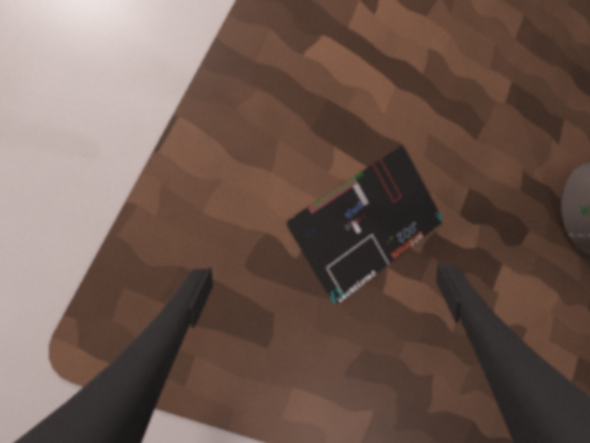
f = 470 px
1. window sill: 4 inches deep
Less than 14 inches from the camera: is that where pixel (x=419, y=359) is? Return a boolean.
true
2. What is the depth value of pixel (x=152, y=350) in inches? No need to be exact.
Somewhere near 5 inches.
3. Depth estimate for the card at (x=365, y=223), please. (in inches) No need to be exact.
Approximately 10 inches.
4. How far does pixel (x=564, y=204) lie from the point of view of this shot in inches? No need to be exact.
Close to 12 inches.
